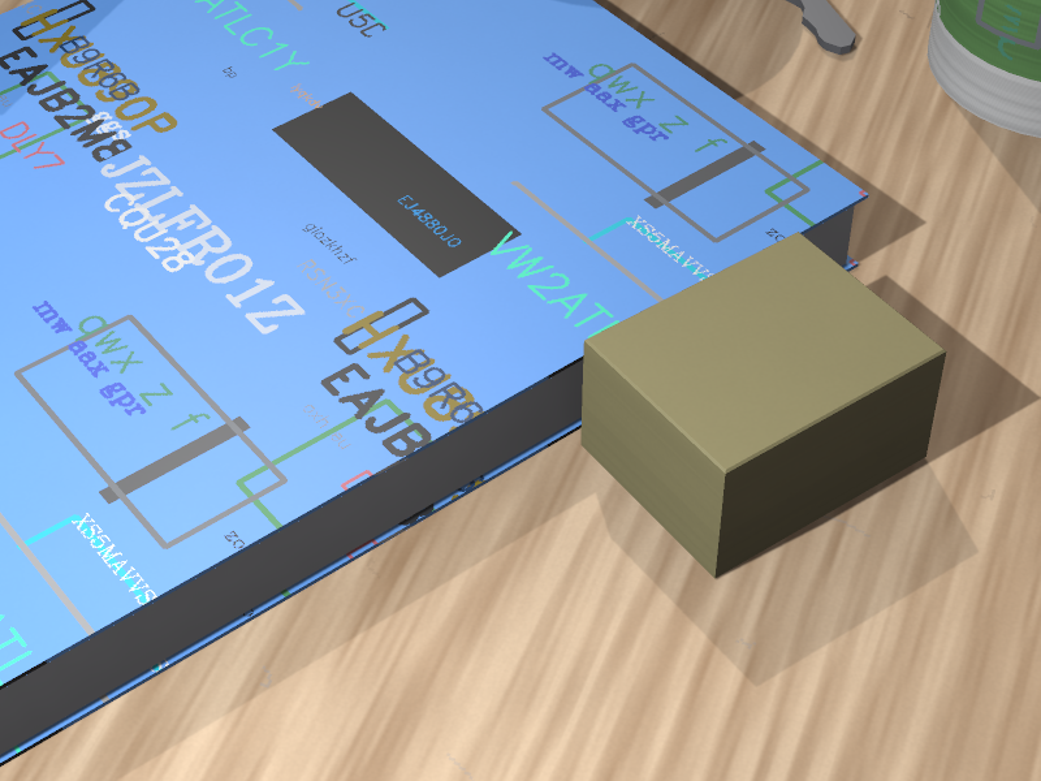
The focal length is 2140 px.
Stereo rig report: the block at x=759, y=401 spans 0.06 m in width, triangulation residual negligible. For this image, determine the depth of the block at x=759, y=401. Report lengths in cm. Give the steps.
True span = 6.0 cm (given)
Edge pixels: (615, 479), (900, 315)
Span in the image = sqrt((900 - 615)**2 + (479 - 315)**2) = 329 px
Distance from the camera = focal length * true span / span in the image = 2140 * 6.0 / 329 = 39.0 cm
